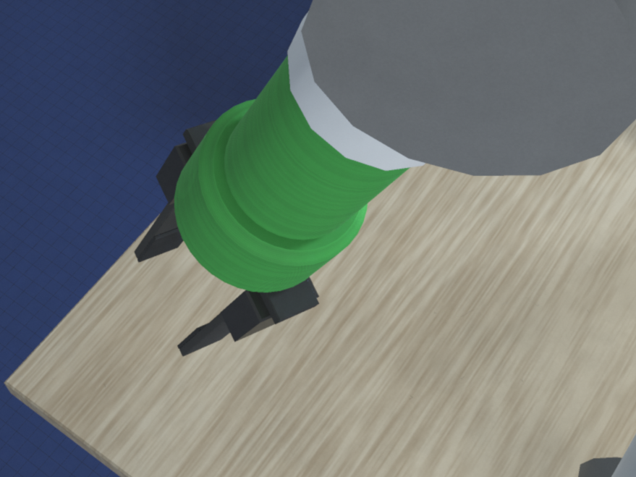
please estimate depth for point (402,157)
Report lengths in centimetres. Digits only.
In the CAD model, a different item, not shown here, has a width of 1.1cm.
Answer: 27.7
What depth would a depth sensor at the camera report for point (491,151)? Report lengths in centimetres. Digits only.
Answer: 23.6
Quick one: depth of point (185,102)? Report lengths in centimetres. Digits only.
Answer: 211.9
